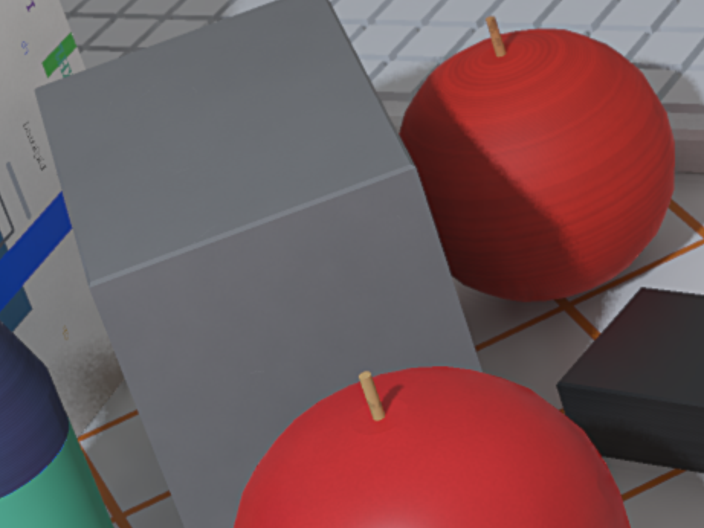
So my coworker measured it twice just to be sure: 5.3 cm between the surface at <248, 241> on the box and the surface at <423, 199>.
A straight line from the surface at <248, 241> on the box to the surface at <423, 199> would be 5.3 cm long.
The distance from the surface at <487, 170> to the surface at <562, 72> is 4.2 cm.
